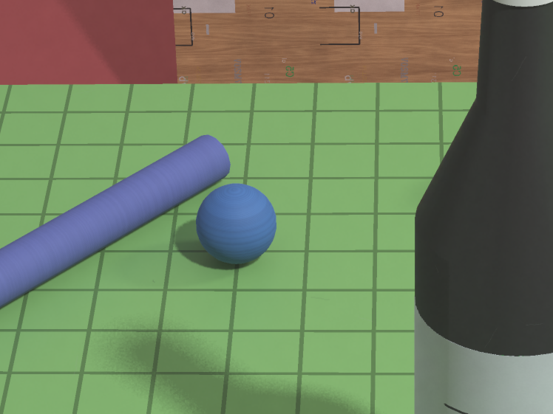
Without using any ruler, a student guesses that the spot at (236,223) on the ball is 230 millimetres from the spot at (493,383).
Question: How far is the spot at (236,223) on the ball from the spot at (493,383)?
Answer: 311 millimetres.

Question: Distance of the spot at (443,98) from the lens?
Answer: 1400 millimetres.

